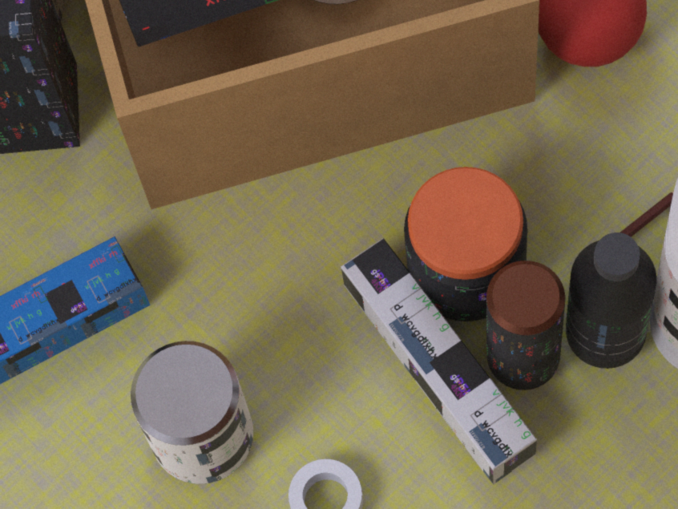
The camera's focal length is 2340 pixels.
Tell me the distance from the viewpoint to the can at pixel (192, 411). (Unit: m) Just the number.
1.58

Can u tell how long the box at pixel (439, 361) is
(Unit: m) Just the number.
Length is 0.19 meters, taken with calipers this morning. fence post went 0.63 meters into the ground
0.19

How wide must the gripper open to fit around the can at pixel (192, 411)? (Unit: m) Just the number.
0.07

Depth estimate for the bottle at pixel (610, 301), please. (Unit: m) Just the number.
1.58

